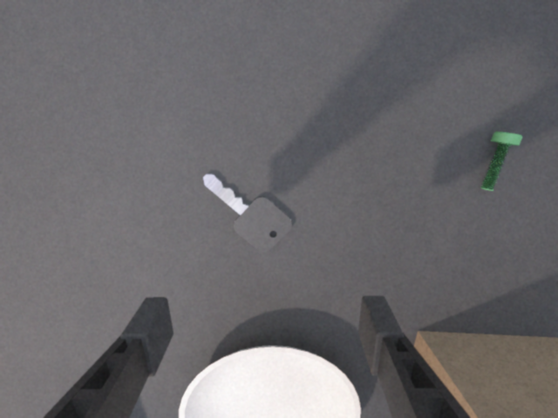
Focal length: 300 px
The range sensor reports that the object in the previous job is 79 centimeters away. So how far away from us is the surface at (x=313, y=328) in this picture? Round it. Seen from the camera, the surface at (x=313, y=328) lies at a depth of 18 centimeters.
